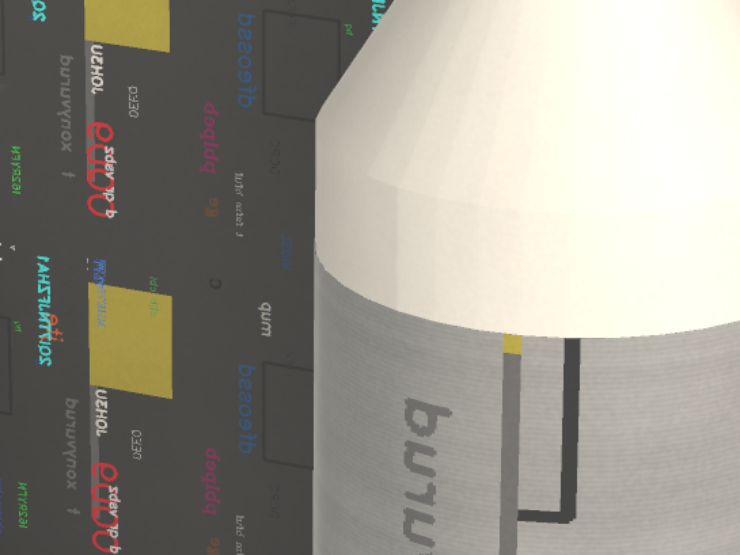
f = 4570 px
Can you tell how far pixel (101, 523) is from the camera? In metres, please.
Its depth is about 0.667 meters.
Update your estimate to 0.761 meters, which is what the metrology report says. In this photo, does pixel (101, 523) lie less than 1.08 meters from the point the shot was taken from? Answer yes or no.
yes
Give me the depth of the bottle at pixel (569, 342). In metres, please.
The depth is 0.638 meters.
